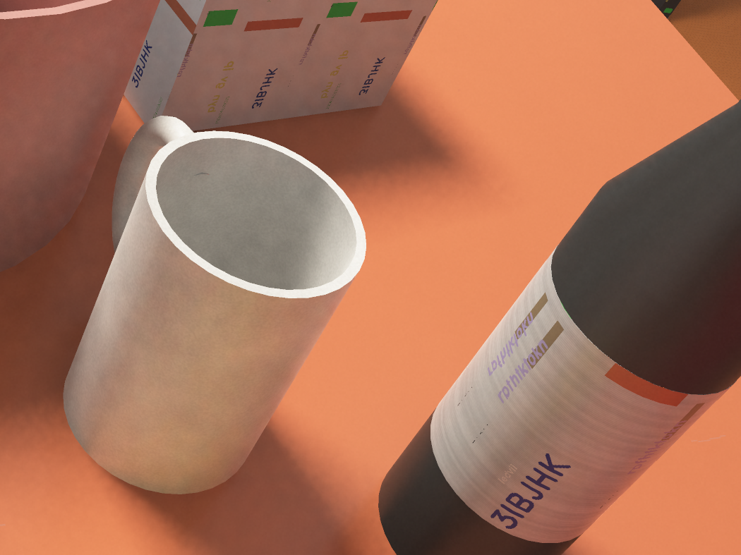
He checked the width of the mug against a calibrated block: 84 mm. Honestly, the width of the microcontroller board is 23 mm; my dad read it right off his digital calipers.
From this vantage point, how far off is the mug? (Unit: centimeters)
41.6 cm
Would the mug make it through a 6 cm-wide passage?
no
